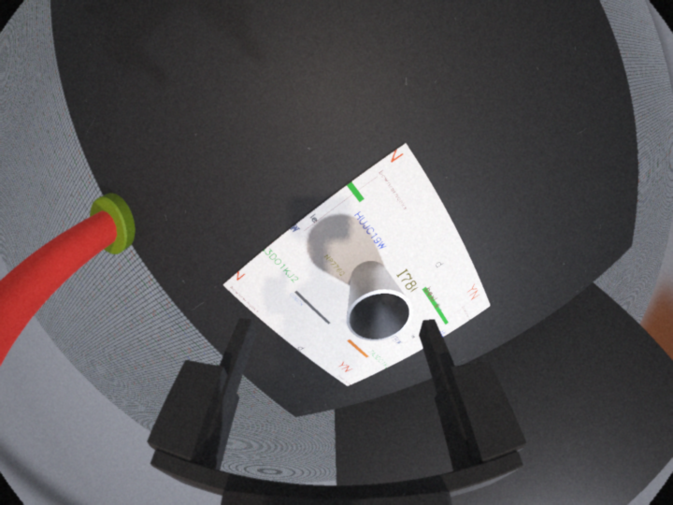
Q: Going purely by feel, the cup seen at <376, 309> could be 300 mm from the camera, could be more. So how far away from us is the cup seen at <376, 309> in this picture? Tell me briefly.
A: Close to 296 mm.
